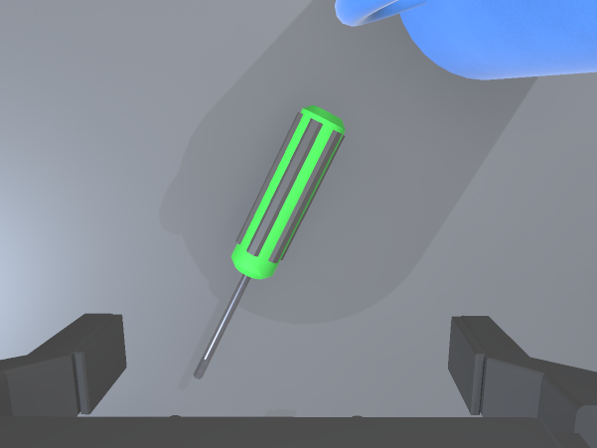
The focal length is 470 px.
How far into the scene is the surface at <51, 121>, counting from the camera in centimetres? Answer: 18.5 centimetres.
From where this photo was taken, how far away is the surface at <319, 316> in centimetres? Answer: 21.8 centimetres.
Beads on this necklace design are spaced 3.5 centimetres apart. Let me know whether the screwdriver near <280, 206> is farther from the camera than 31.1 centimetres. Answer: Nope.
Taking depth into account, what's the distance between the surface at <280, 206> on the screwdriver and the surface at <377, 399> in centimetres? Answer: 11.8 centimetres.
